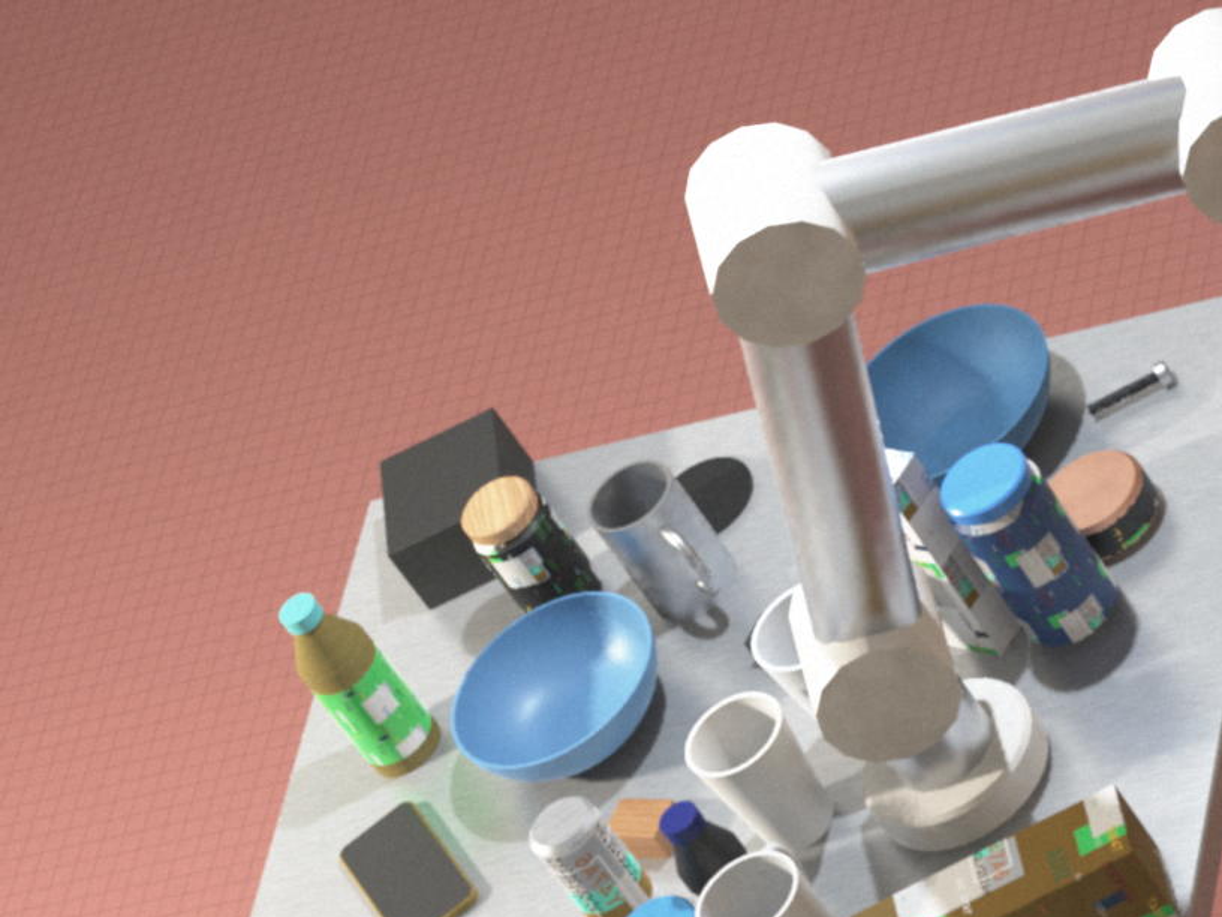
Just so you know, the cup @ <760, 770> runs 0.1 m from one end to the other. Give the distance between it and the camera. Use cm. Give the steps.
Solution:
True span ≈ 10.0 cm (your figure)
Edges: (710, 711), (827, 828)
Apparent span = √((827 − 710)² + (828 − 711)²) = 165 px
Focal length ≈ 7170 px
Depth = focal length × true span ÷ apparent span = 7170 × 10.0 ÷ 165 = 434.5 cm
